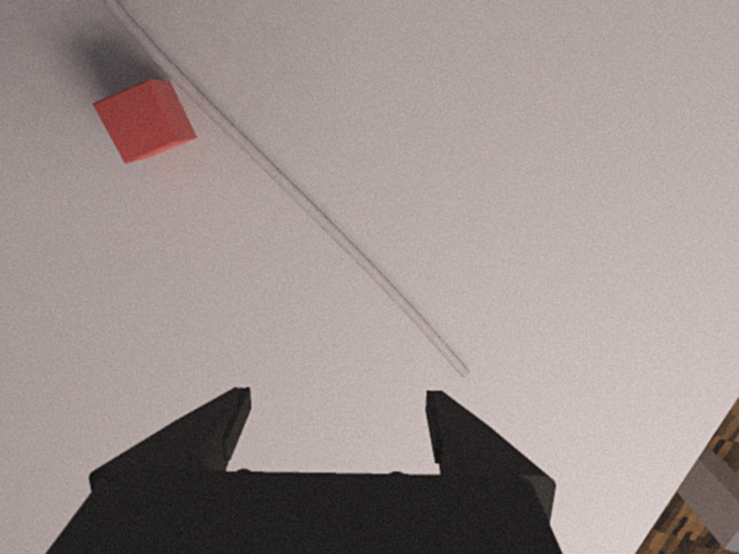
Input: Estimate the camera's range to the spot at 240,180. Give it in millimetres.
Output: Roughly 289 millimetres.
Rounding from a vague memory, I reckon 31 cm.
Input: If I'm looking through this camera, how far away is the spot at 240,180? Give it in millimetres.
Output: Roughly 289 millimetres from the viewpoint.
